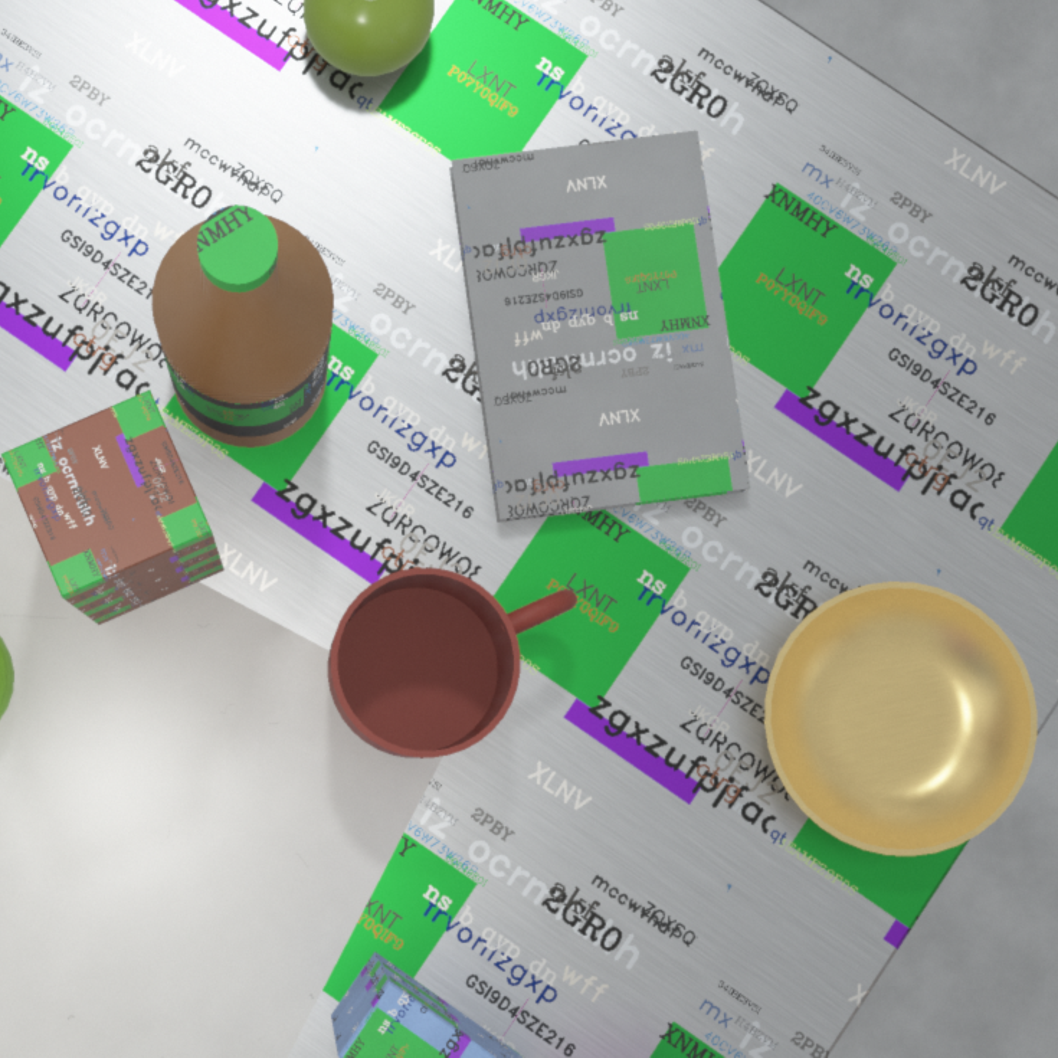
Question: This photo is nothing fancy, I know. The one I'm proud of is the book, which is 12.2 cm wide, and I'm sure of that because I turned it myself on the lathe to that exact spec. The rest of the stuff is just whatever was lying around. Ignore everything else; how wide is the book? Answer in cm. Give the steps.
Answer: Actual size = 12.2 cm (as stated)
No estimate is needed, so the answer is 12.2 cm.
